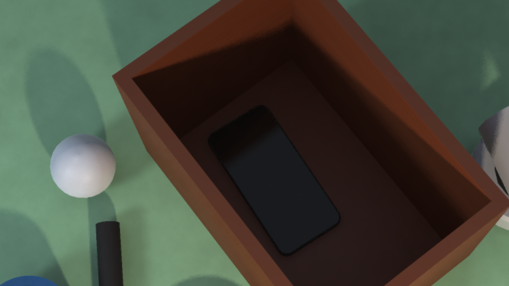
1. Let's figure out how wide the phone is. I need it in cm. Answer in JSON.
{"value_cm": 7.5}
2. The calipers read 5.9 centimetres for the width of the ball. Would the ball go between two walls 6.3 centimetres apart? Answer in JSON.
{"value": true}
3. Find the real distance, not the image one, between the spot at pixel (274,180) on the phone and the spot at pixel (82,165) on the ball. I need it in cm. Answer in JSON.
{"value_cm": 18.1}
